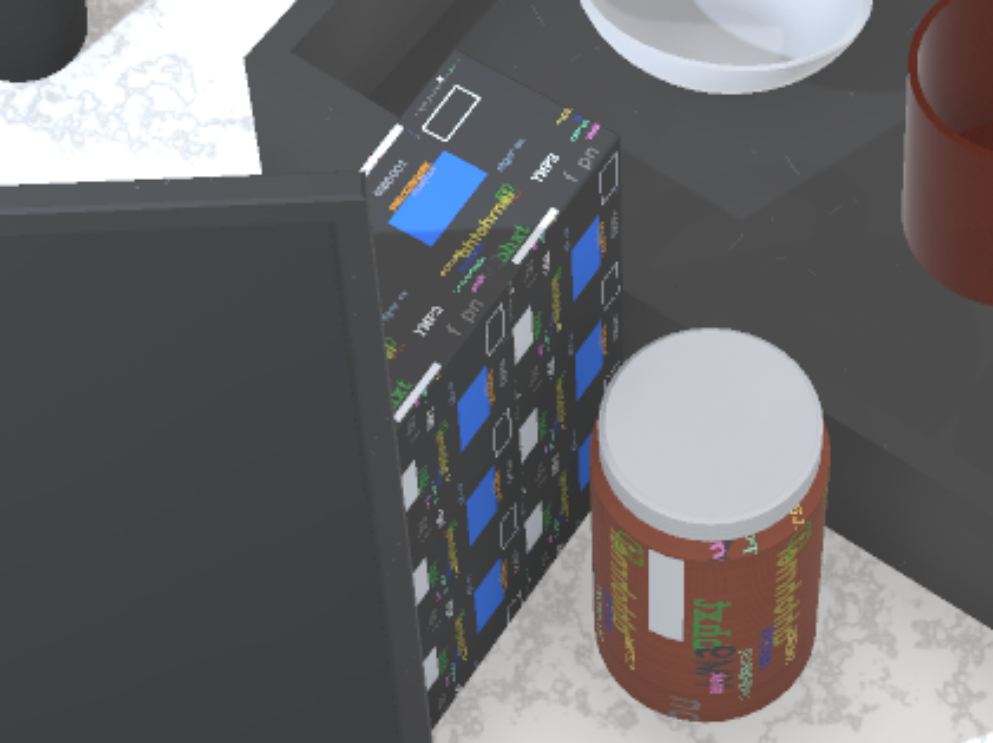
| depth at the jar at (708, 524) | 46.1 in |
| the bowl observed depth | 54.3 in |
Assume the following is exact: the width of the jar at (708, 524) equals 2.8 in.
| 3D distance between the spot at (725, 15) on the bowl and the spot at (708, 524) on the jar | 10.7 in |
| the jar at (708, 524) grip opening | 2.8 in |
